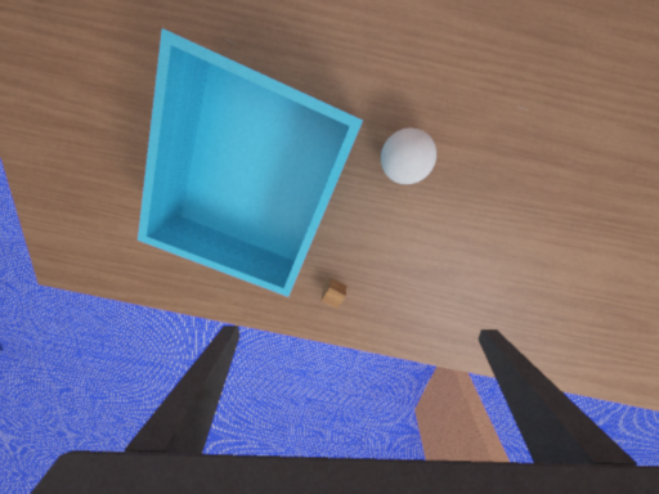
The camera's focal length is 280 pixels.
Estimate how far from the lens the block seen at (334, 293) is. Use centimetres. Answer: Close to 28.4 cm.
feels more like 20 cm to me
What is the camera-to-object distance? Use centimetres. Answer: Somewhere near 28.4 cm.
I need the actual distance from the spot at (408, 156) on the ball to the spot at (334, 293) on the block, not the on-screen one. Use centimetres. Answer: Looks like 15 cm.
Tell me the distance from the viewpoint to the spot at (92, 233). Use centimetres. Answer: Looks like 29.6 cm.
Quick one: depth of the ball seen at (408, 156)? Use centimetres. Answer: Estimated at 20.2 cm.
